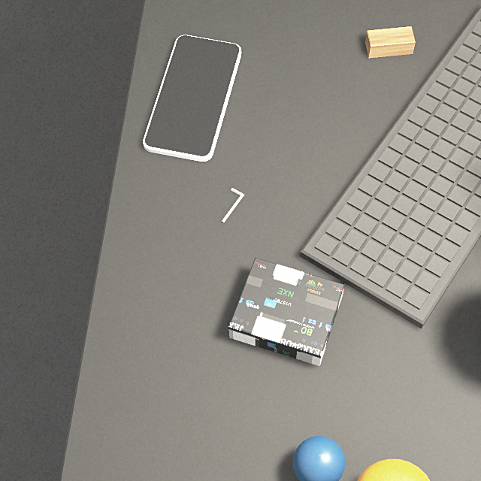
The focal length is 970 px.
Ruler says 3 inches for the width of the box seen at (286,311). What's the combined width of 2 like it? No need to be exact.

6 inches

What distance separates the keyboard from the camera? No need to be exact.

33 inches

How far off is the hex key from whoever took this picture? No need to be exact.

33 inches

